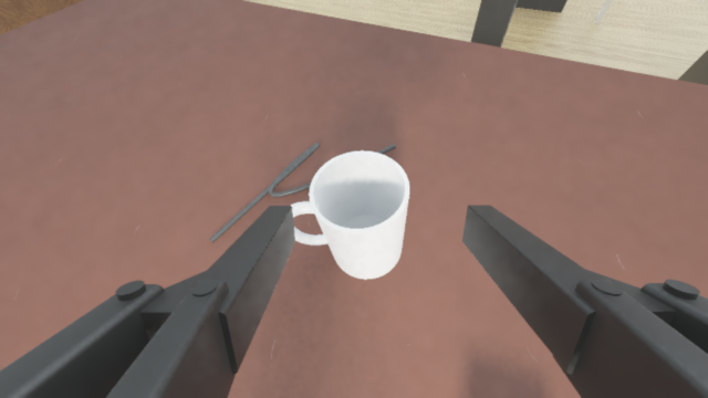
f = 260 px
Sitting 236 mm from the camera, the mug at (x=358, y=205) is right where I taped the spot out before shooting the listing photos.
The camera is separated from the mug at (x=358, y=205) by 236 mm.
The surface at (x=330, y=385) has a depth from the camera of 182 mm.
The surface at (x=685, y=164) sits 252 mm from the camera.
